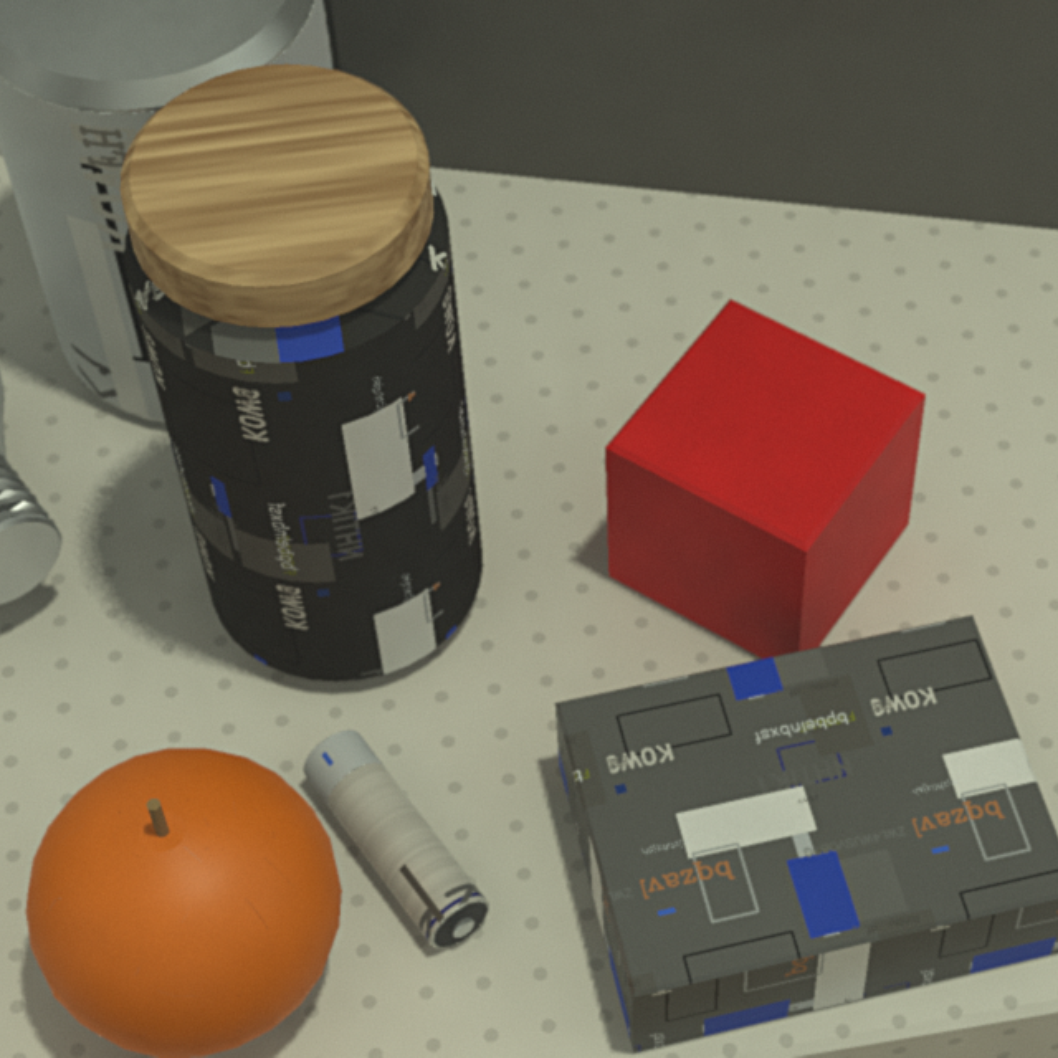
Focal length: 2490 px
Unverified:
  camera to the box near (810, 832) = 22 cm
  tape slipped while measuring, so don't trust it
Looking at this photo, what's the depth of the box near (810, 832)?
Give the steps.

Real size ≈ 9.2 cm
Opposite edges: (589, 879), (1033, 774)
Size in the image = √((1033 − 589)² + (879 − 774)²) = 456 px
Depth = focal length × real size ÷ size in the image = 2490 × 9.2 ÷ 456 = 50.2 cm
